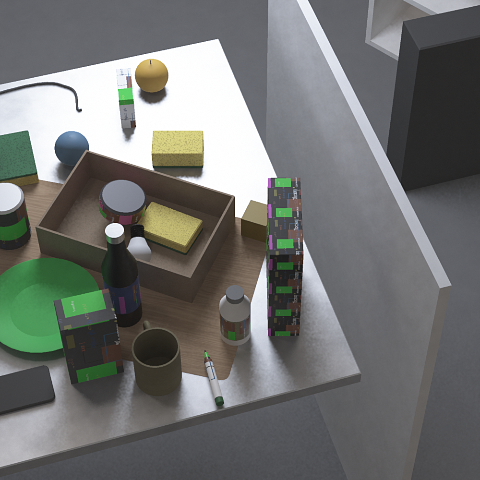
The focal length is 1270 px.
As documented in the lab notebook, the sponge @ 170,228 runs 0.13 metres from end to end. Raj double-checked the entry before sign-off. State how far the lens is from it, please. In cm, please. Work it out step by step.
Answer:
Real span = 13.0 cm (given)
Edges: (141, 218), (196, 239)
Span in the image = √((196 - 141)² + (239 - 218)²) = 59 px
Depth = focal length × real span / span in the image = 1270 × 13.0 / 59 = 279.8 cm
